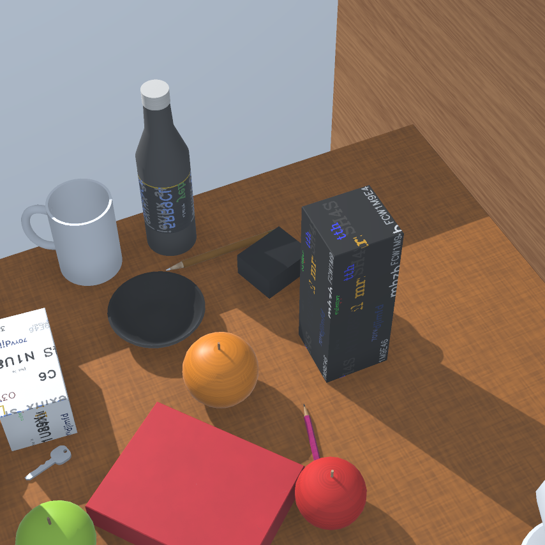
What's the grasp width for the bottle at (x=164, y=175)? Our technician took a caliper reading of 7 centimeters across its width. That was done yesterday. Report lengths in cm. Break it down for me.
Physical size = 7.0 cm, as given
Answer: 7.0 cm
